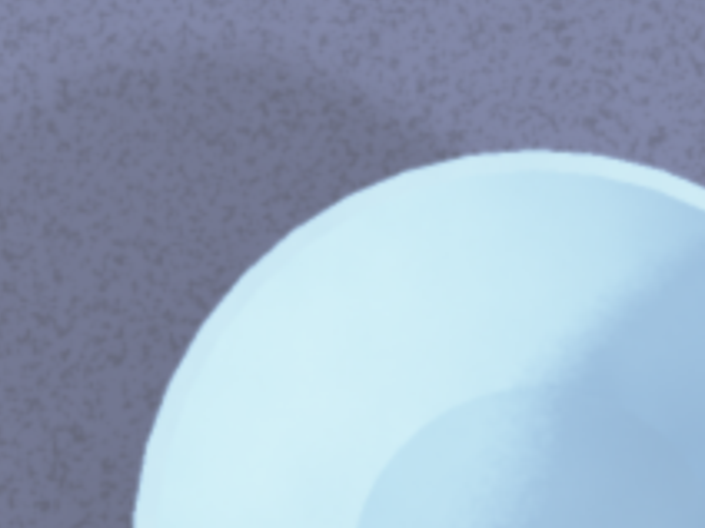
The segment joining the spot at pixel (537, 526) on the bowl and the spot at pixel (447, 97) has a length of 8 cm.
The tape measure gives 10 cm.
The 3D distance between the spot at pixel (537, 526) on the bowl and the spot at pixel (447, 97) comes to 10 cm.
